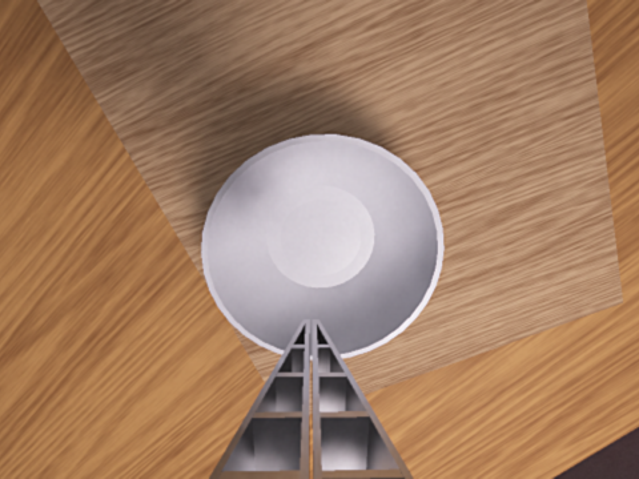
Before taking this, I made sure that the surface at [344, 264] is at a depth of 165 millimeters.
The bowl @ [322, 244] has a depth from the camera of 161 millimeters.
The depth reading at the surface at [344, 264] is 165 millimeters.
